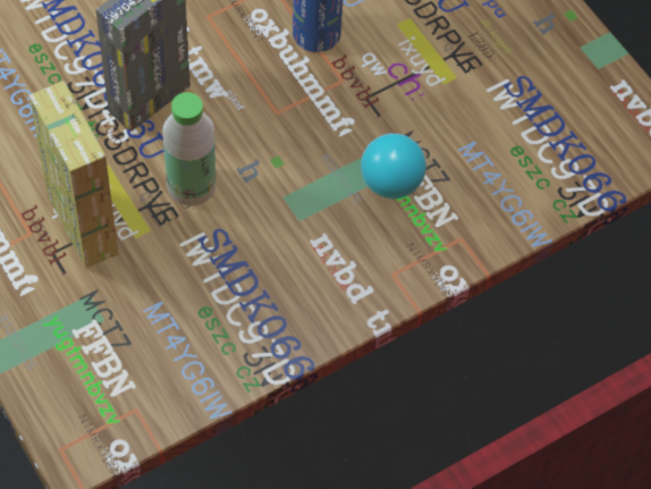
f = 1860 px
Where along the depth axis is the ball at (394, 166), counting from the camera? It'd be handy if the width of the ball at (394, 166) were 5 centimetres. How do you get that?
Actual span ≈ 6.5 cm
Endpoints: (361, 166), (425, 166)
Span in pixels = 425 − 361 = 64 px
Depth = focal length × actual span / span in pixels = 1860 × 6.5 / 64 = 188.9 cm
